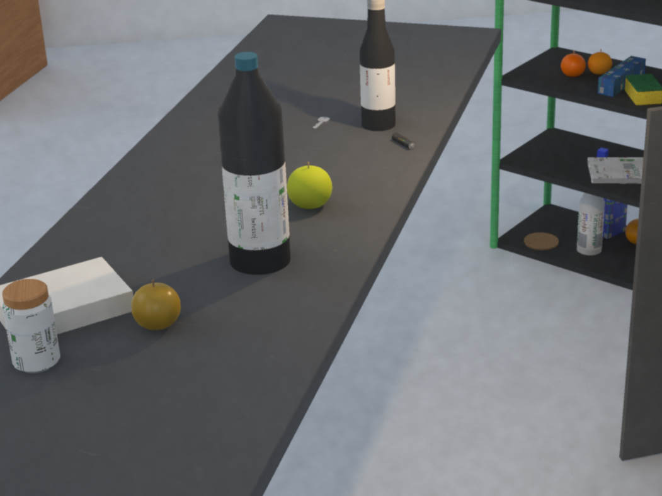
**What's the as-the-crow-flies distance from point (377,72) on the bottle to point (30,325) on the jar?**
About 0.86 meters

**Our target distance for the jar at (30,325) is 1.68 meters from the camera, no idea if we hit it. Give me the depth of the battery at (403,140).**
About 2.26 meters

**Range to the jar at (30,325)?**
About 1.65 meters

